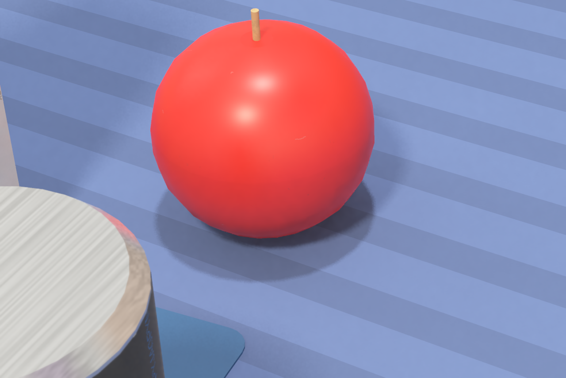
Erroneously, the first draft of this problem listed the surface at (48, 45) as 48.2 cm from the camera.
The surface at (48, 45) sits 60.1 cm from the camera.
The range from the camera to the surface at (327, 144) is 45.4 cm.
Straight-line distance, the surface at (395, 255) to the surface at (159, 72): 14.6 cm.
